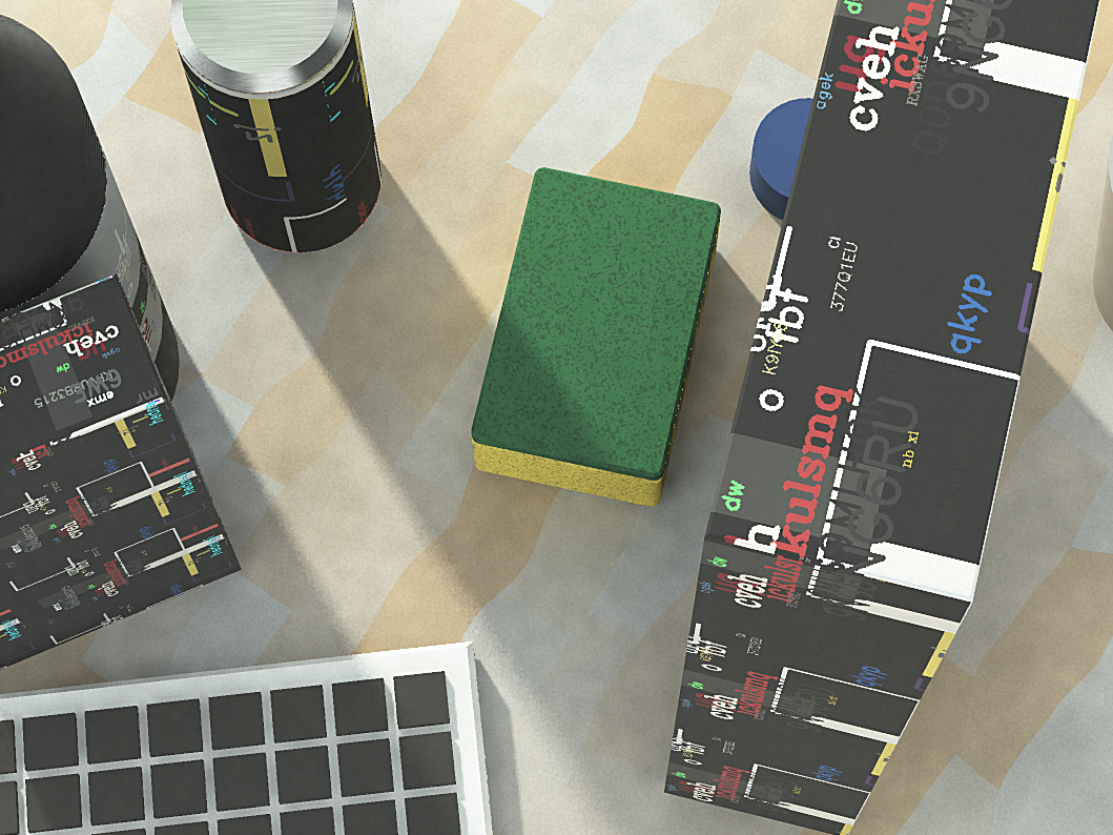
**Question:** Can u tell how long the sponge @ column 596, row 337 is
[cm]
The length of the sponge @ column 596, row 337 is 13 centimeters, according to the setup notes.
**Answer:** 13

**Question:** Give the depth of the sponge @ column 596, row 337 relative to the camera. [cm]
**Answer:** 115.2

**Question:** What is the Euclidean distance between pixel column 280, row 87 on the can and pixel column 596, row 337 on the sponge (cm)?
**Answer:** 18.1

